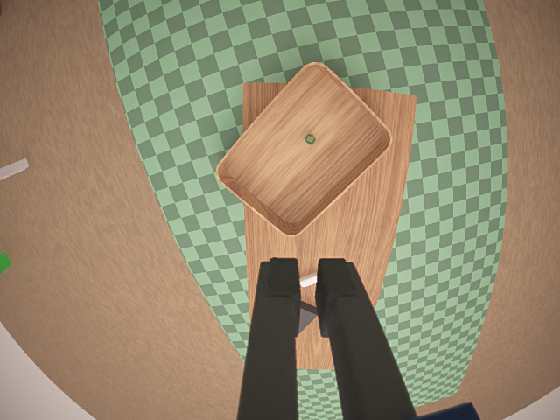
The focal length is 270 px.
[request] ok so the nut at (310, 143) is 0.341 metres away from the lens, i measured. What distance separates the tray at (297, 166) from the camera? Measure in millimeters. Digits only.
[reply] 362
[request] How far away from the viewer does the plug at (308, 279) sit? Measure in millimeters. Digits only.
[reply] 423
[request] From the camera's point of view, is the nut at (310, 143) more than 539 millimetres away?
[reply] Nope
